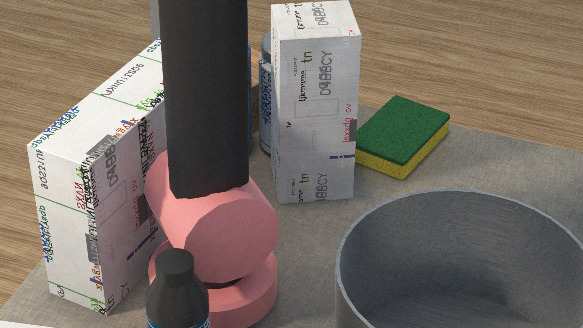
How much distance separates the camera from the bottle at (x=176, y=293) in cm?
86.6 cm
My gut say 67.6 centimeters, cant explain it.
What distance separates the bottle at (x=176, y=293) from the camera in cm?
86.6 cm
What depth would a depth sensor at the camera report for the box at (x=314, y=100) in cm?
104.6 cm
